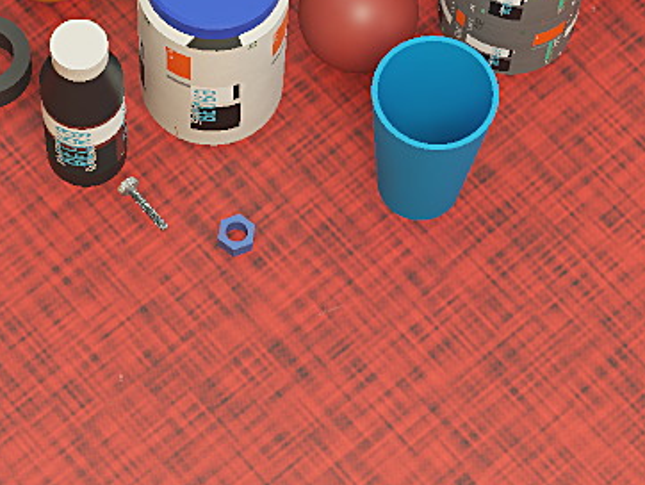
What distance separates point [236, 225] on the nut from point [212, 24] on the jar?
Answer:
~0.5 feet.
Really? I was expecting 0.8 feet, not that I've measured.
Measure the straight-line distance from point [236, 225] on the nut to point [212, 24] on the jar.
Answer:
~0.5 feet.
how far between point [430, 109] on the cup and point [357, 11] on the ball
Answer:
~0.2 feet.
